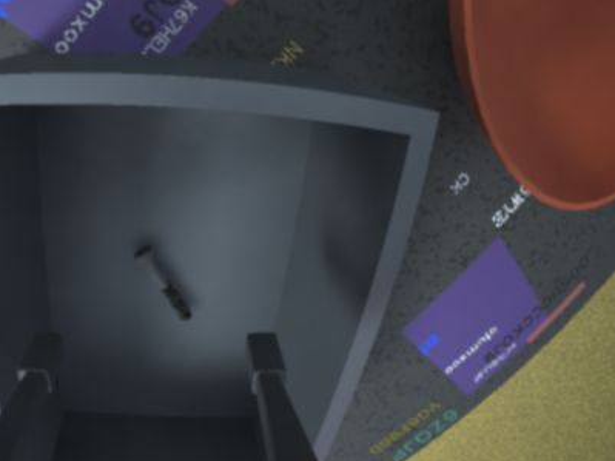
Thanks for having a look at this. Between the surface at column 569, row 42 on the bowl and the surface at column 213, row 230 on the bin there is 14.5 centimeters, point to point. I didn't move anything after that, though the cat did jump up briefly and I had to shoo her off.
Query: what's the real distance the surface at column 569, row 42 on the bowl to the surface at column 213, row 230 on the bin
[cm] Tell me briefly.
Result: 14.5 centimeters
